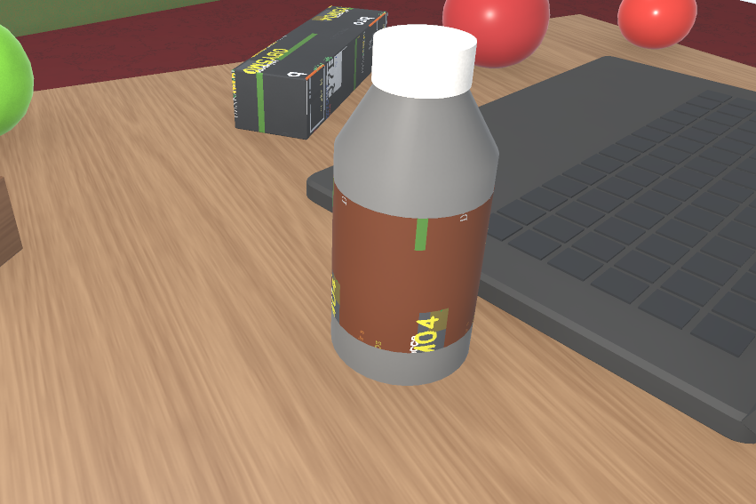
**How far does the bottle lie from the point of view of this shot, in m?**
0.19

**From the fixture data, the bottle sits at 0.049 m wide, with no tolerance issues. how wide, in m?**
0.049

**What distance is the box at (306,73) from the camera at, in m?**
0.39

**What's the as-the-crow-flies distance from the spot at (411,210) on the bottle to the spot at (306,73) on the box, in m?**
0.217

